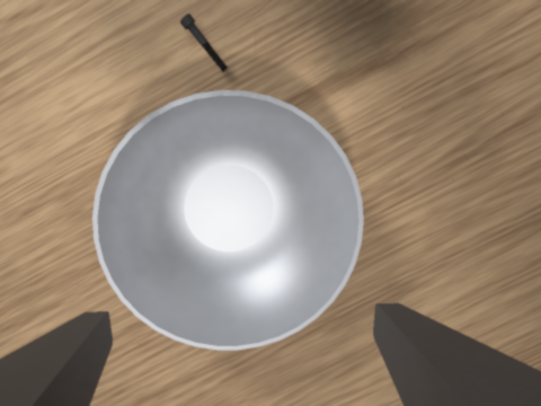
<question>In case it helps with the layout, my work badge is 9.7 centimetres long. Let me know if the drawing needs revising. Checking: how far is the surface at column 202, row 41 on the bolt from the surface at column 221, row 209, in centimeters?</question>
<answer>roughly 12 centimetres</answer>
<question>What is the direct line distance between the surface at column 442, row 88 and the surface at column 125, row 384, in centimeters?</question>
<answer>roughly 35 centimetres</answer>
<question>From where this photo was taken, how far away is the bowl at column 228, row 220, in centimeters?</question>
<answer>roughly 30 centimetres</answer>
